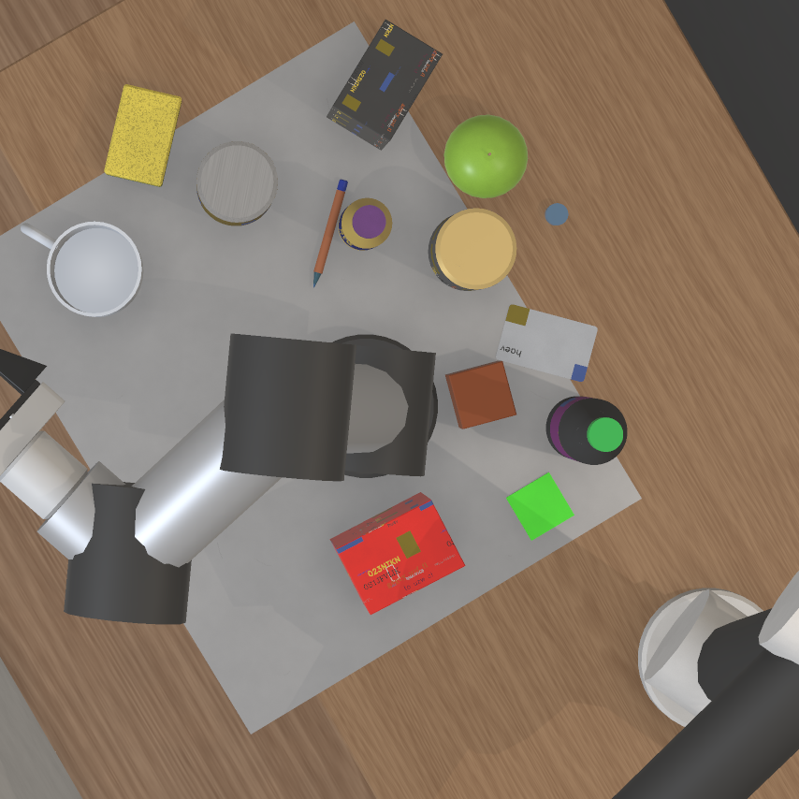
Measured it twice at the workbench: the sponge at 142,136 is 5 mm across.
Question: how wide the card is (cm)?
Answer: 5 cm

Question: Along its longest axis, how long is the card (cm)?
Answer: 9 cm

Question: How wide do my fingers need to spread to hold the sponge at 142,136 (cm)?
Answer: That 5 mm doesn't fit this picture. I'd estimate 5 cm.

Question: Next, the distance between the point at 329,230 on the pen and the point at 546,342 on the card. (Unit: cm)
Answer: 23 cm

